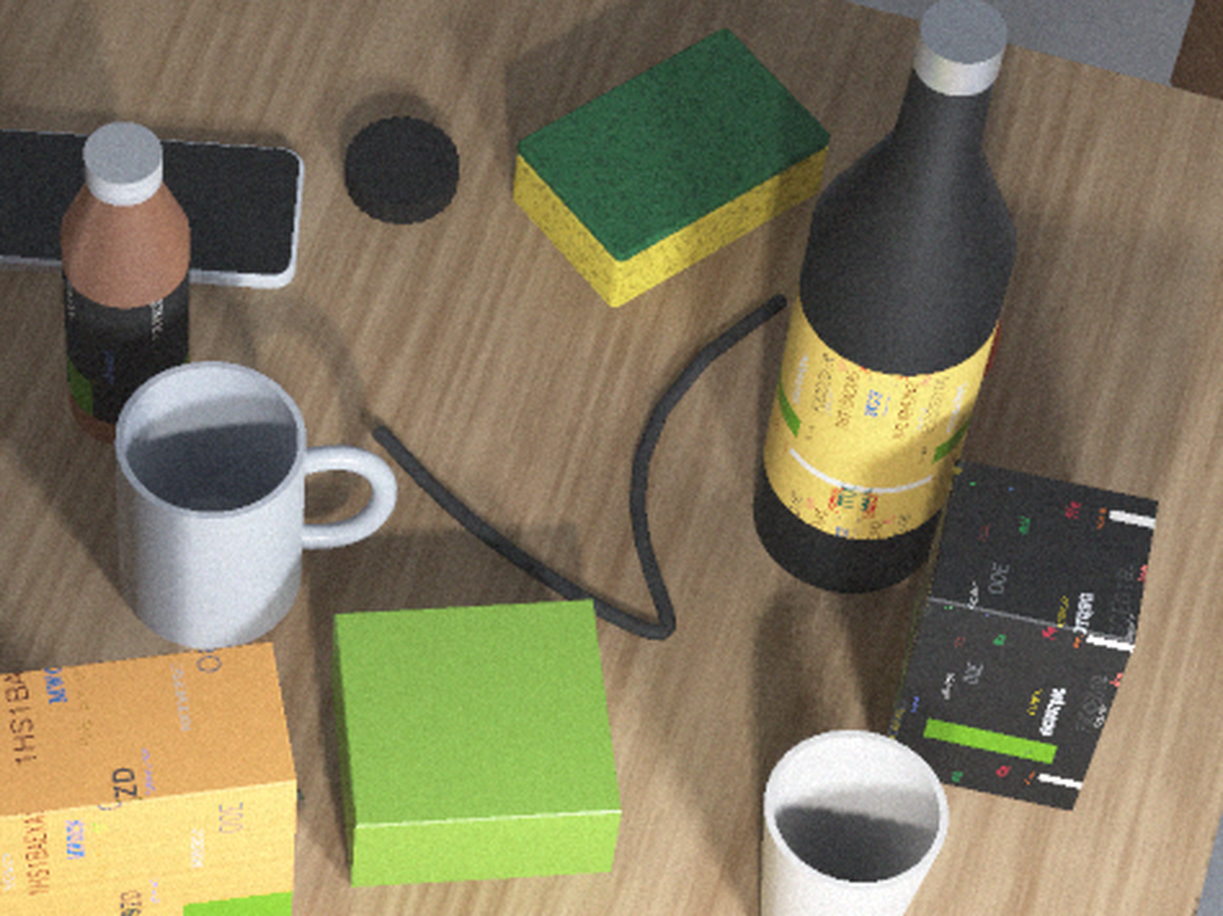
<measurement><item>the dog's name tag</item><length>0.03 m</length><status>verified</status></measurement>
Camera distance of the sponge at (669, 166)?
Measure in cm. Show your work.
True size ≈ 12.0 cm
Opposite edges: (547, 235), (791, 96)
Size in the image = √((791 - 547)² + (235 - 96)²) = 281 px
Focal length ≈ 4110 px
Depth = focal length × true size / size in the image = 4110 × 12.0 / 281 = 175.5 cm
